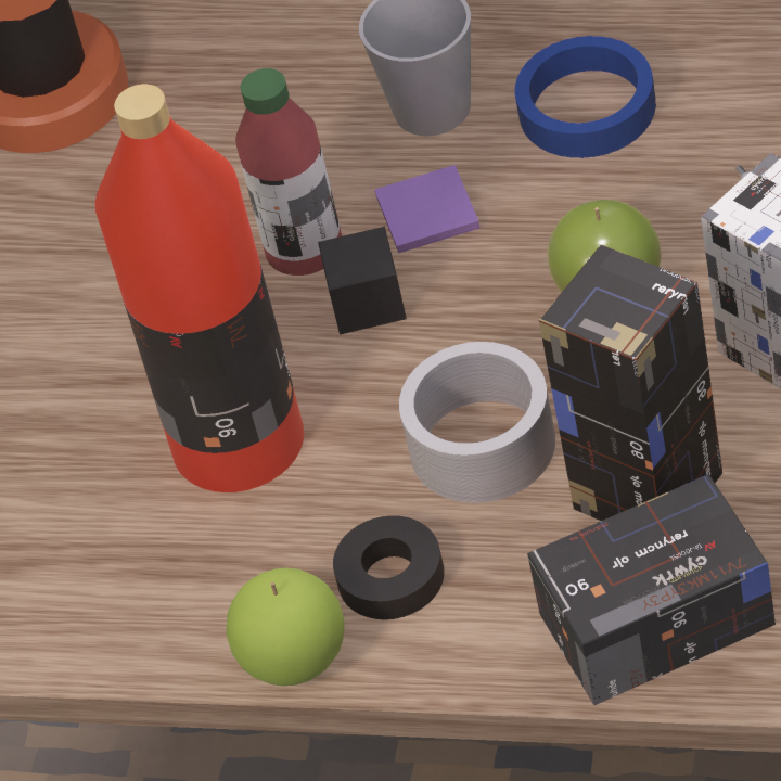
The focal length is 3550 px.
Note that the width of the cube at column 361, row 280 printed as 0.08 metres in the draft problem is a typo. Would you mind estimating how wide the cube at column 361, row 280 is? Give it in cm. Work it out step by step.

Depth ≈ 234.0 cm
Opposite edges: (328, 288), (395, 272)
Size in the image = √((395 - 328)² + (288 - 272)²) = 69 px
Actual size = depth × size in the image / focal length = 234.0 × 69 / 3550 = 4.5 cm
